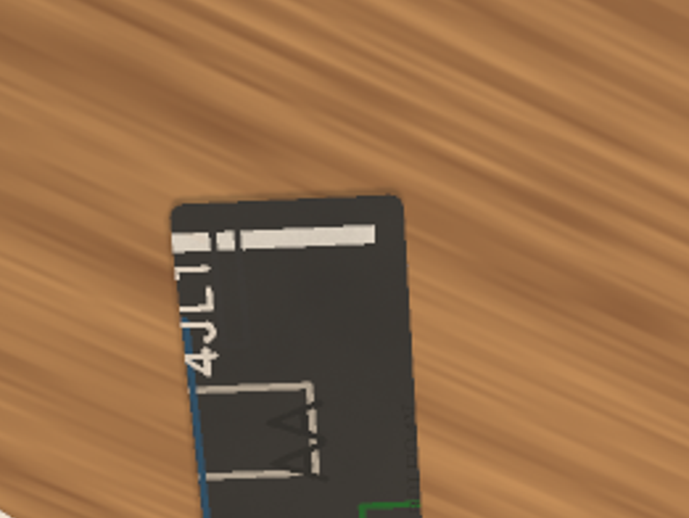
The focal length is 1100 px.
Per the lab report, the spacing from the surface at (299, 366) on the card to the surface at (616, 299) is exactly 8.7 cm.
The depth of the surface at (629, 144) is 27.5 cm.
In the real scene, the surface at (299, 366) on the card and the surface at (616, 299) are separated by 8.7 cm, point to point.
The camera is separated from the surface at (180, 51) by 27.8 cm.
